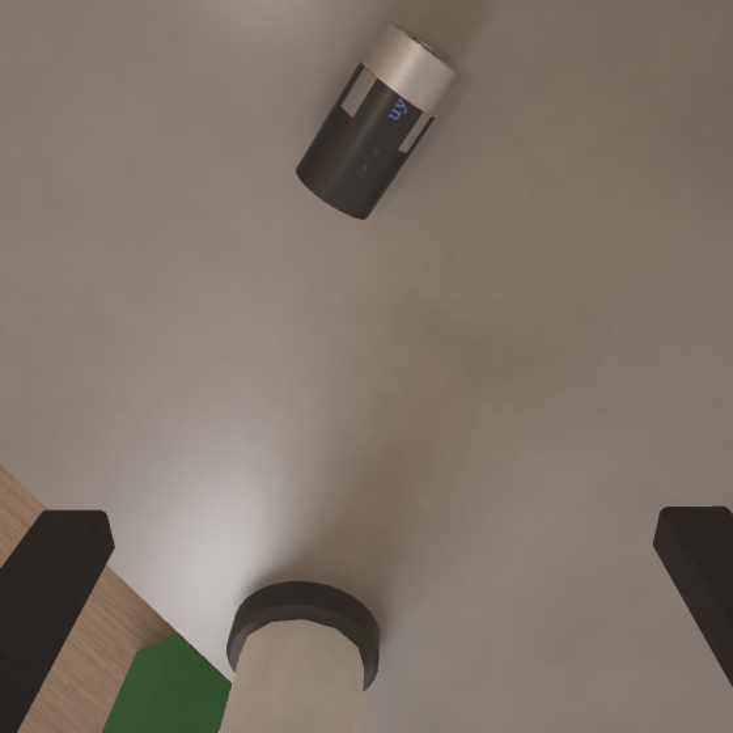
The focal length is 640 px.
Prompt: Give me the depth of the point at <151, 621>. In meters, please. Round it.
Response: 1.29 m

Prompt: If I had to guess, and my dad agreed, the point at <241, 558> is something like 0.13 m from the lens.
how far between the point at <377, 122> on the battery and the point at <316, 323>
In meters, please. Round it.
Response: 0.1 m

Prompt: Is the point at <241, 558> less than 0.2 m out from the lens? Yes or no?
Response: no

